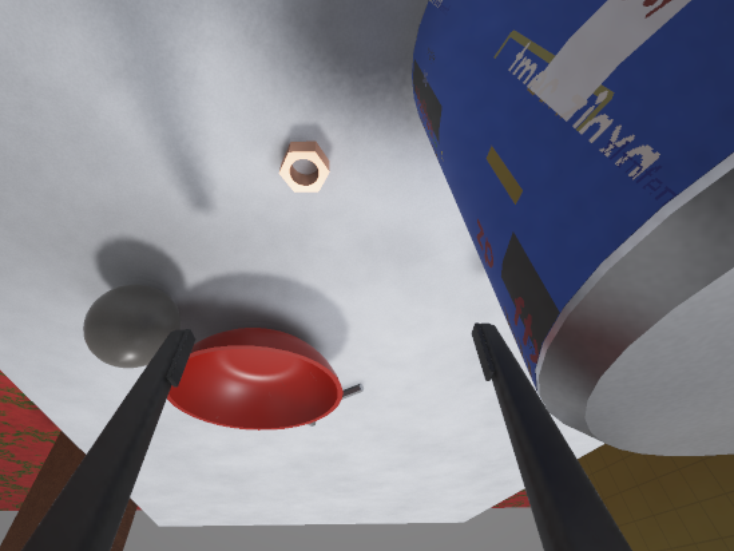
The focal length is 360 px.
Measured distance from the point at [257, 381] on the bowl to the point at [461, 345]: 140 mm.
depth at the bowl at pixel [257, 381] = 240 mm
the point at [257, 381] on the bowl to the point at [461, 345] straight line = 140 mm
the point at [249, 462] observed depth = 367 mm
